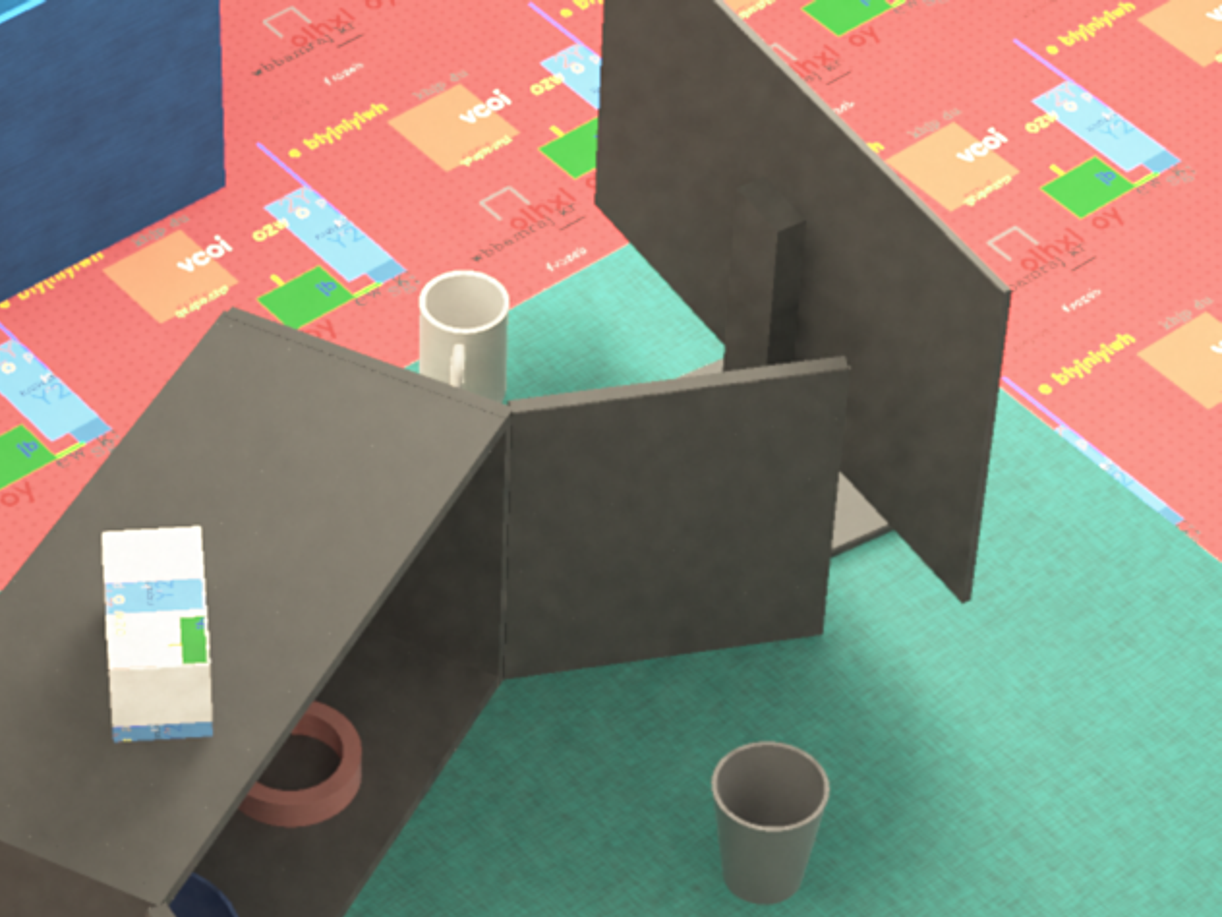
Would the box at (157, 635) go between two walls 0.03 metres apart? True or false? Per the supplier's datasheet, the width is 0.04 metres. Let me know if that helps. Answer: False
